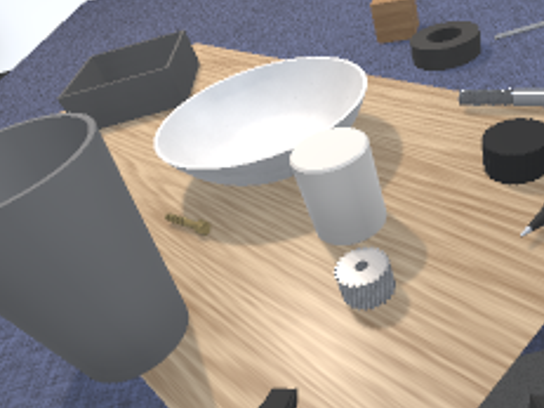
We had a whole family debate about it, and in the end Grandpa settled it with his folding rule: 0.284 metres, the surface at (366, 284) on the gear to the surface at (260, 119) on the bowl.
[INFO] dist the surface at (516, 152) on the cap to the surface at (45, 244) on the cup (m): 0.278
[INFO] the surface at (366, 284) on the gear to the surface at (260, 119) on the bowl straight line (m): 0.284
